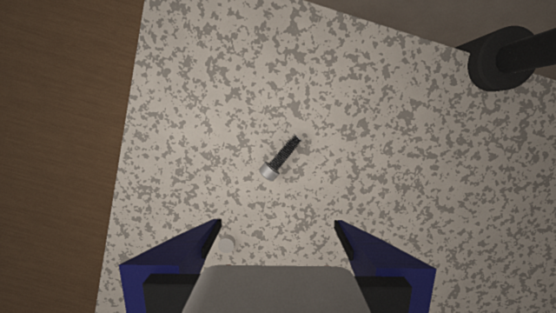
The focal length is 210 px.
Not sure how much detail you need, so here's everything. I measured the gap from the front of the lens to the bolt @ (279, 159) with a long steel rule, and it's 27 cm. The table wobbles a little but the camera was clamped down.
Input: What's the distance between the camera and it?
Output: 27 cm
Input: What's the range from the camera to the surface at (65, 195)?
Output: 83.8 cm
